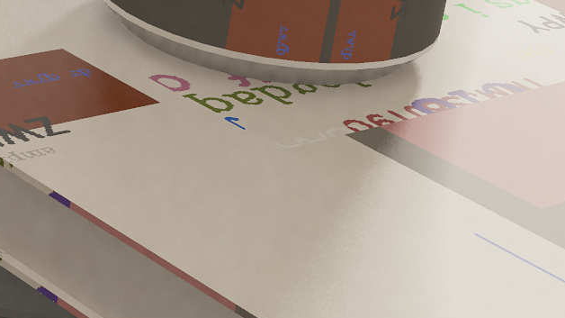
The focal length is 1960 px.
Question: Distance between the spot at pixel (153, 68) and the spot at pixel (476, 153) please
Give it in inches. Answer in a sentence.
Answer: From the spot at pixel (153, 68) to the spot at pixel (476, 153) it is 1.9 inches.

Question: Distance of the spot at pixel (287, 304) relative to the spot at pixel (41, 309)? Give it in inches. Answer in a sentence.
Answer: From the spot at pixel (41, 309) to the spot at pixel (287, 304) it is 1.4 inches.

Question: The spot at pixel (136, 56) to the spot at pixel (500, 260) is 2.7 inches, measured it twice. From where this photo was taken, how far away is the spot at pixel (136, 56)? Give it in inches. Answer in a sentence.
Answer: The distance from the camera to the spot at pixel (136, 56) is 10.9 inches.

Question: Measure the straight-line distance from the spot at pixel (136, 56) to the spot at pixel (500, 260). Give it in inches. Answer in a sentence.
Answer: The spot at pixel (136, 56) and the spot at pixel (500, 260) are 2.7 inches apart.

